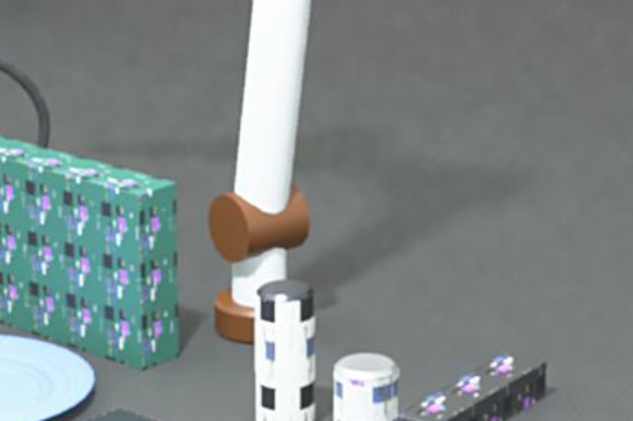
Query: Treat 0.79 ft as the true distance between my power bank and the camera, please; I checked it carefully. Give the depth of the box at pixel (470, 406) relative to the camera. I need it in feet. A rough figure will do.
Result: 8
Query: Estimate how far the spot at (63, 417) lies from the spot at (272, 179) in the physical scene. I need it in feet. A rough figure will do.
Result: 1
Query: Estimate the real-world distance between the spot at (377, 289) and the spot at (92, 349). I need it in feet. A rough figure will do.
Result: 1
